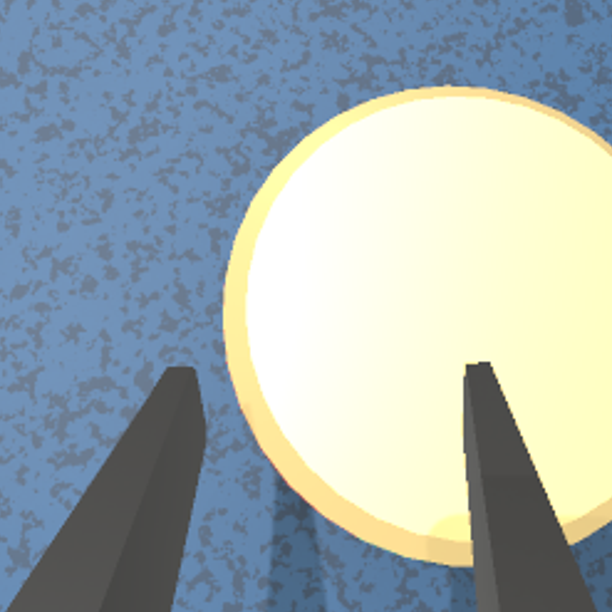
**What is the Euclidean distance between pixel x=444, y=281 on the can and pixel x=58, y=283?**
about 81 mm

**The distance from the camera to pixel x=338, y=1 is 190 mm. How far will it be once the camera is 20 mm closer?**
170 mm

